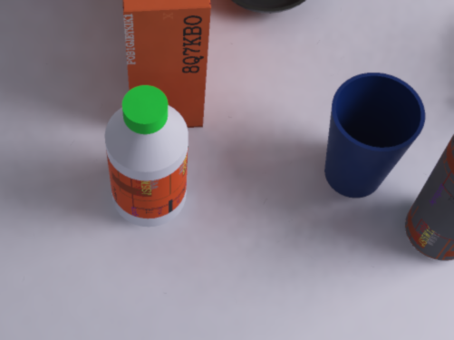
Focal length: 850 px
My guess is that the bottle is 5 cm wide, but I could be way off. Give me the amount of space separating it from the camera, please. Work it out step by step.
Physical span ≈ 5.5 cm
Endpoints: (107, 155), (187, 155)
Span in pixels = 187 - 107 = 80 px
Depth = focal length * physical span / span in pixels = 850 * 5.5 / 80 = 58.4 cm
